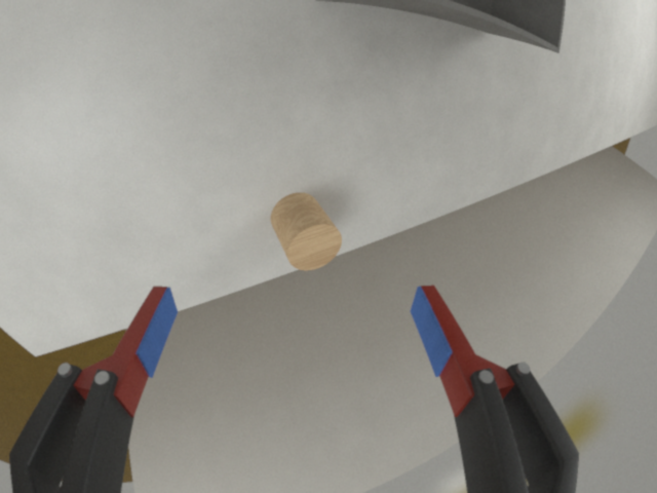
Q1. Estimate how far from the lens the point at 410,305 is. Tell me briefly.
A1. Roughly 0.496 m.

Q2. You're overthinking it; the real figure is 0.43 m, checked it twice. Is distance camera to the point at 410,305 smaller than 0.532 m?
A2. Yes

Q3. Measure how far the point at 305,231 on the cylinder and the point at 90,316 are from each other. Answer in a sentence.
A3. It comes to 0.186 m.

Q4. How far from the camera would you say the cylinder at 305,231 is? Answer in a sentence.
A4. The camera is 0.17 m from the cylinder at 305,231.

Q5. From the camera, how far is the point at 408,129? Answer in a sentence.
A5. That's 0.201 m.

